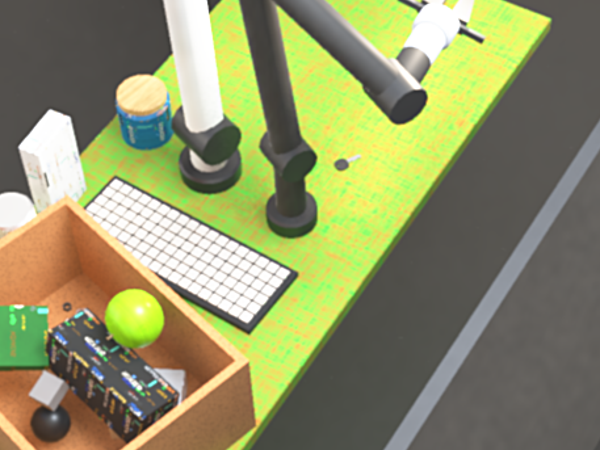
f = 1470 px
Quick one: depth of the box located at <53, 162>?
approx. 2.24 m
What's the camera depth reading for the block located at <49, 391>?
approx. 2.03 m
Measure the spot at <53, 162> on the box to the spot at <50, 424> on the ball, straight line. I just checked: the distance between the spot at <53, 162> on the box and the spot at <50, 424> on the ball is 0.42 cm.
I think there's been a mix-up: it looks like 0.42 m, not 0.42 cm.
